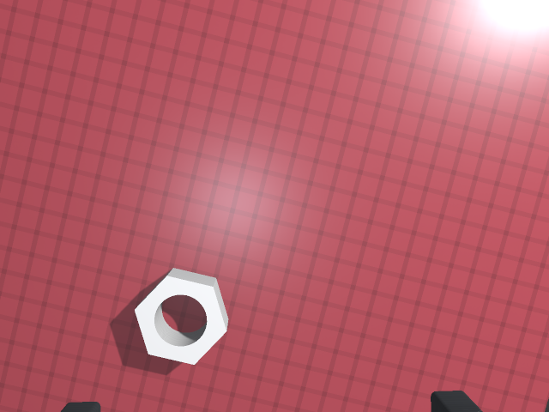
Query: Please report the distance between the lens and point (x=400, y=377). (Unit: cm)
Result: ~26.7 centimetres
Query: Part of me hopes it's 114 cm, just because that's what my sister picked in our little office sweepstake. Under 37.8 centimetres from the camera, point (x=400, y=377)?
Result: Yes
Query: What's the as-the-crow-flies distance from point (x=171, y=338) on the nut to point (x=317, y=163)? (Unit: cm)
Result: ~11.2 centimetres
